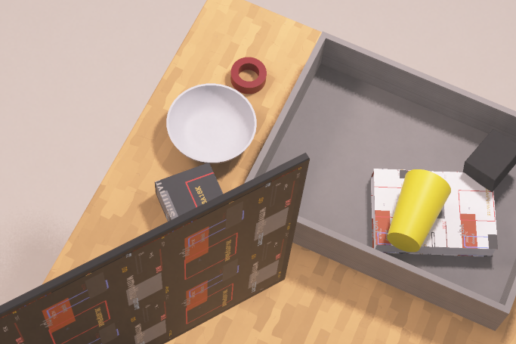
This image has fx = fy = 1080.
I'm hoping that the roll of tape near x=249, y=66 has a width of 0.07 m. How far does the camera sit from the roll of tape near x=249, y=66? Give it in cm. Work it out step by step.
True size ≈ 5.4 cm
Endpoints: (230, 75), (266, 75)
Size in pixels = 266 - 230 = 36 px
Depth = focal length * true size / size in pixels = 1080 * 5.4 / 36 = 162.0 cm
